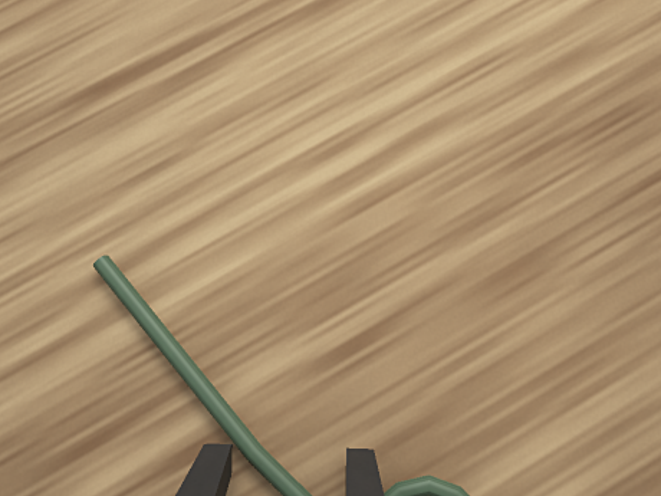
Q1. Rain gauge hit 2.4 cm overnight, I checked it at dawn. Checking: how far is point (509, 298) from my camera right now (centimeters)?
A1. 18

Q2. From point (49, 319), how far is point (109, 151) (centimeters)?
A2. 4.4

